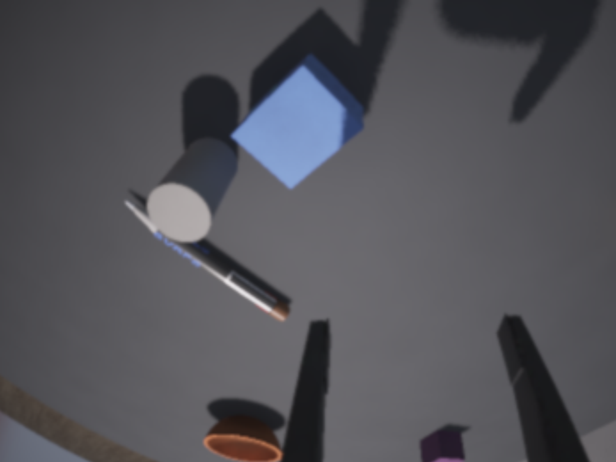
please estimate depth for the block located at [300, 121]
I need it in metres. 0.139 m
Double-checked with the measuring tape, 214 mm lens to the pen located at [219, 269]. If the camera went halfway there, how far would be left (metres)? 0.107 m
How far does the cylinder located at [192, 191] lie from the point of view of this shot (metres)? 0.141 m
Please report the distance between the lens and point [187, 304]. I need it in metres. 0.251 m
